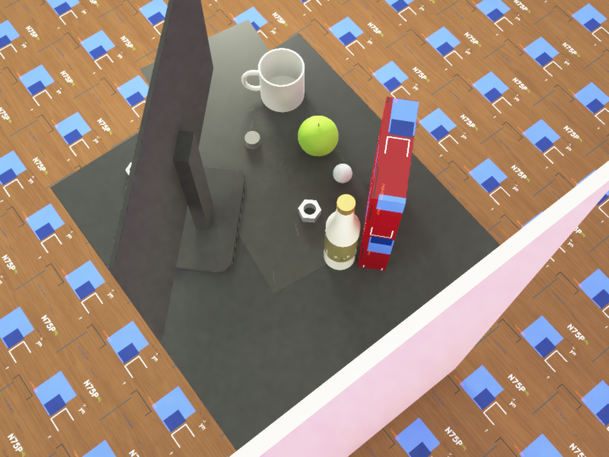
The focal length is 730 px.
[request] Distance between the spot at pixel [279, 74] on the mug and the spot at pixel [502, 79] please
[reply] Roughly 1218 mm.
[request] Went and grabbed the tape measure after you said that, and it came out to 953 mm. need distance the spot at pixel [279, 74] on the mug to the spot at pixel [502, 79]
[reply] It comes to 953 mm.
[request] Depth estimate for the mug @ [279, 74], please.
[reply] Depth: 1200 mm.
